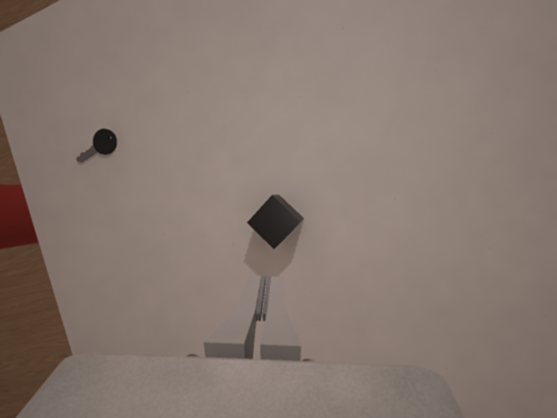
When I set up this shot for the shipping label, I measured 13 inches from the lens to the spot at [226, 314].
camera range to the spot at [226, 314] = 13 inches
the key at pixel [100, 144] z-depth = 13.6 inches
